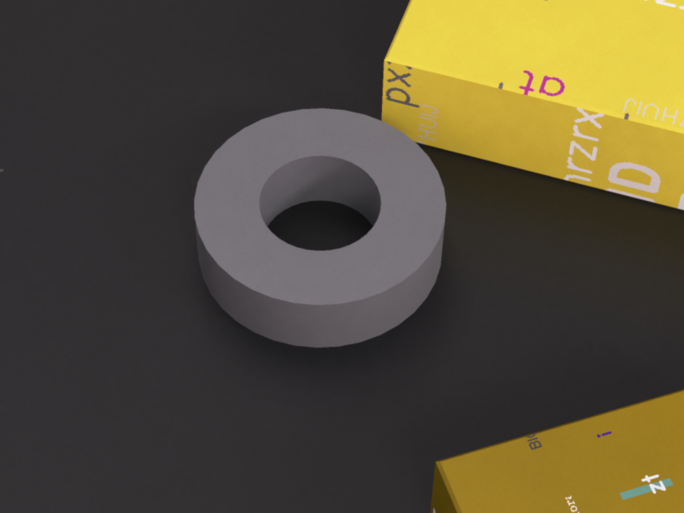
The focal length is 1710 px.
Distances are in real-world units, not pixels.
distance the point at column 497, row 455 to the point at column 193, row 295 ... 10.3 cm
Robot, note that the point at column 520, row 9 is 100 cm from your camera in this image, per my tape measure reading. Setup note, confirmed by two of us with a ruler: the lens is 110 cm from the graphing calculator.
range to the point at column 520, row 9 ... 100 cm
